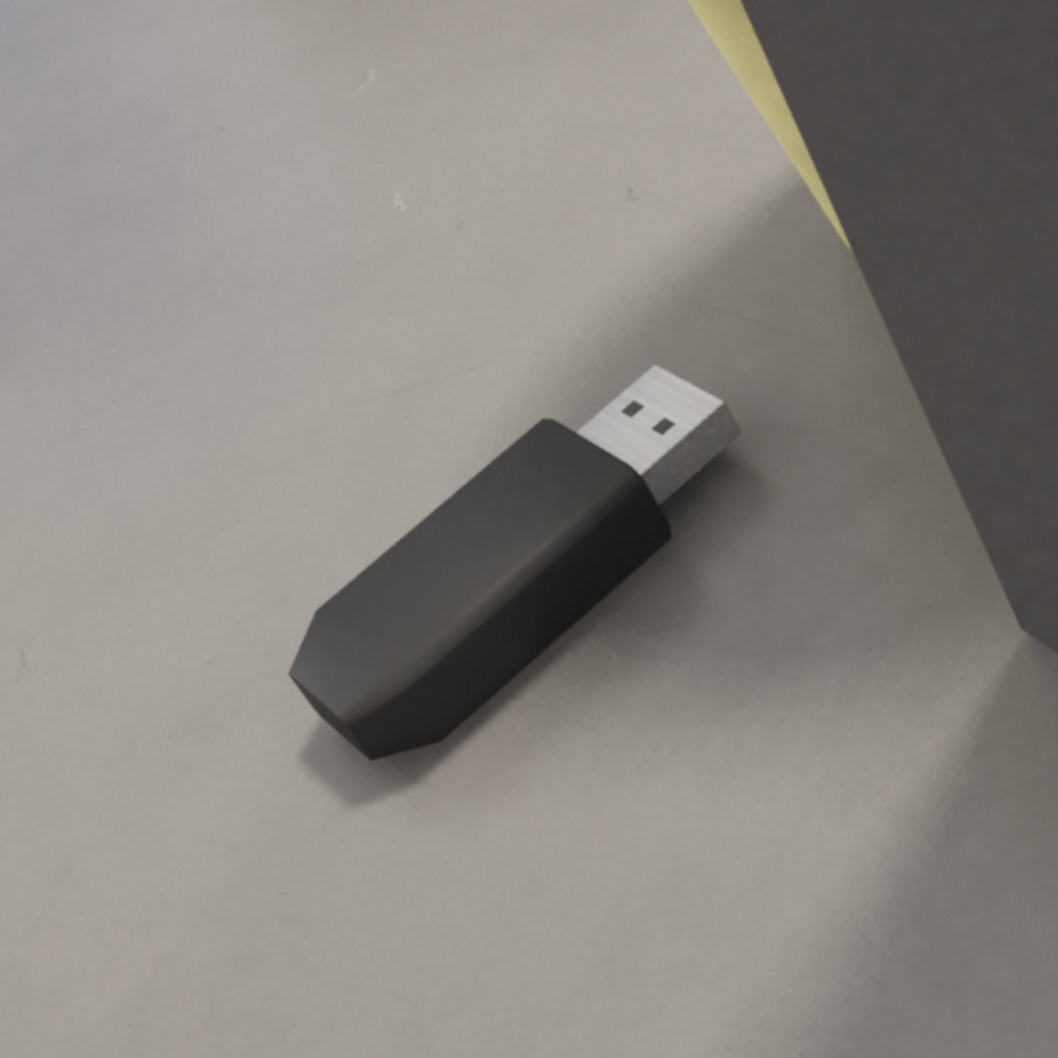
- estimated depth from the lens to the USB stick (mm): 227
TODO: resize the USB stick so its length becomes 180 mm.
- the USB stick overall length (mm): 49
